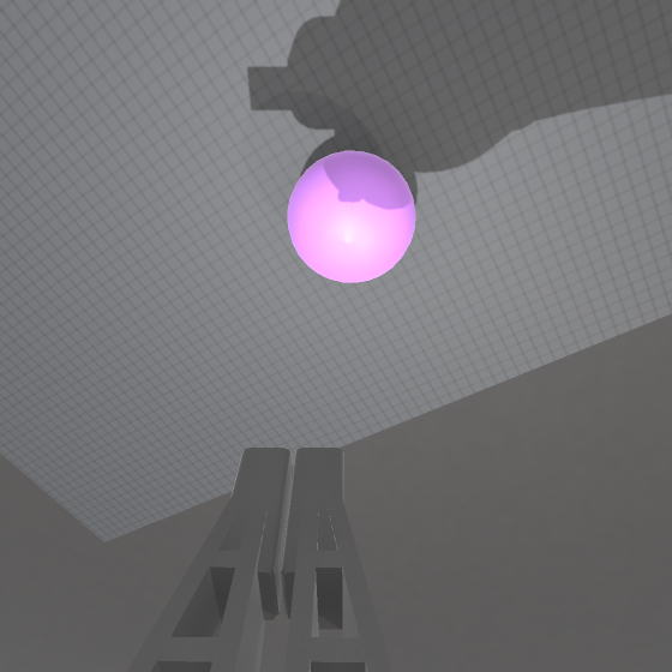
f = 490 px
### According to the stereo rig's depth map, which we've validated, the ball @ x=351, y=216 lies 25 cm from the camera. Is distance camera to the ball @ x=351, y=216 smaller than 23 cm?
no

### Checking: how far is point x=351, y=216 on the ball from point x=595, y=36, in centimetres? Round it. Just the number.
17

